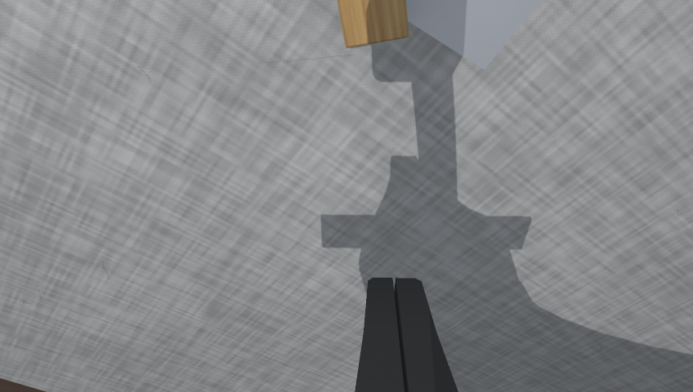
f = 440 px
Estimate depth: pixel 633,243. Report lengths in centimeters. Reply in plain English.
27.3 cm from the camera.
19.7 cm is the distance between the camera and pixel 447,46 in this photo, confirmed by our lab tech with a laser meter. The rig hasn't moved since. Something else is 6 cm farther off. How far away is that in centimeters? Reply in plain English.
It works out to 25.7 cm.
